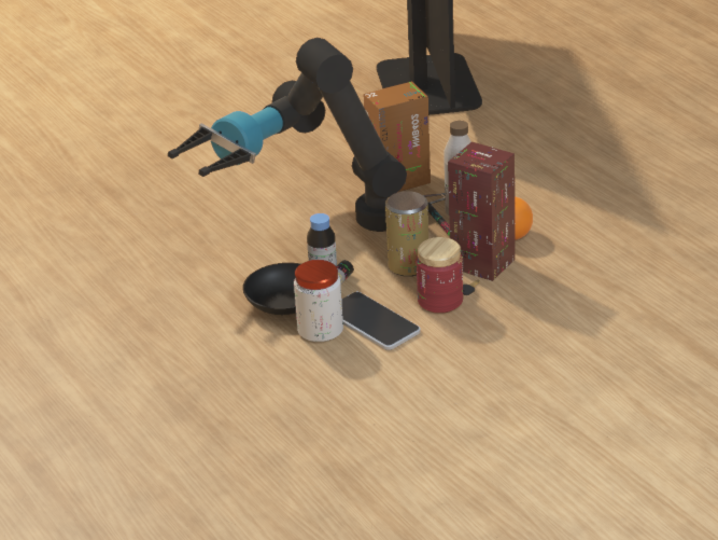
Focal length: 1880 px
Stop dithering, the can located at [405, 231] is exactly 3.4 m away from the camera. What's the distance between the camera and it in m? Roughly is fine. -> 3.4 m
